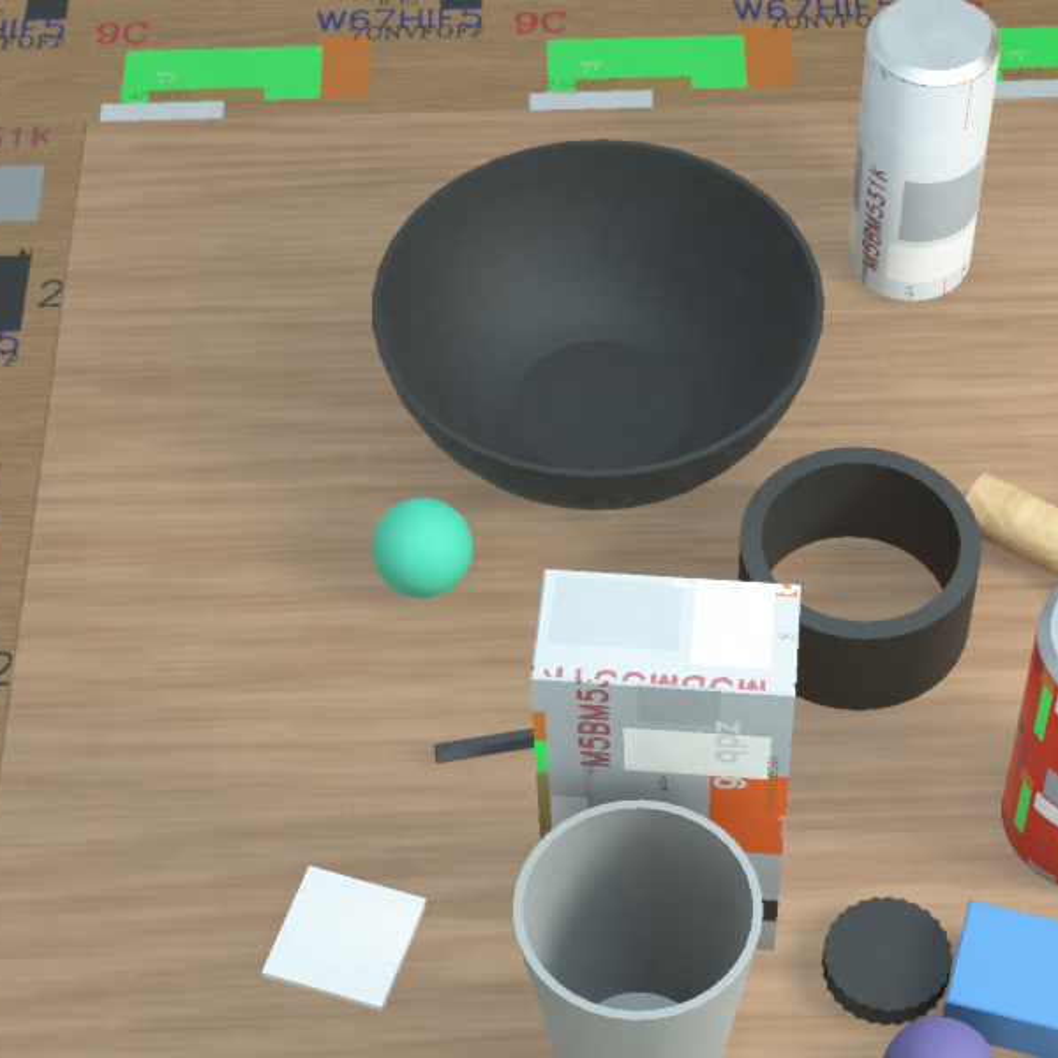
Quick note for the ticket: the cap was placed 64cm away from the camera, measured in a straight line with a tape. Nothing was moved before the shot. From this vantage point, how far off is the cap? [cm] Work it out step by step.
Distance from the camera = 64.0 cm, as given
So the depth is 64.0 cm.
